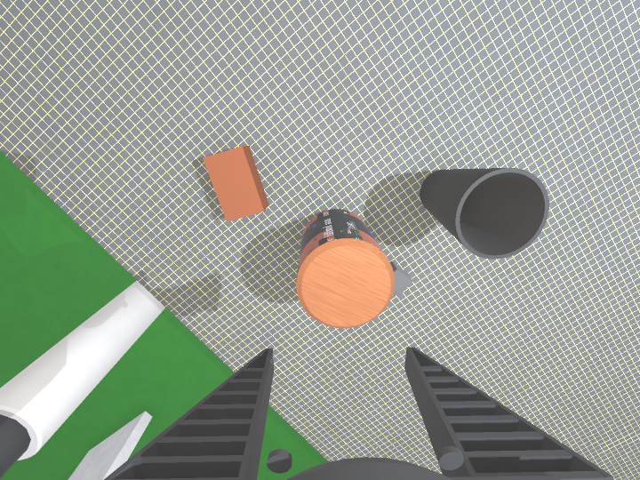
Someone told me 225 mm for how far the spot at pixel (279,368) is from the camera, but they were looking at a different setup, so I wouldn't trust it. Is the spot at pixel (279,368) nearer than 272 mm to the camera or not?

no

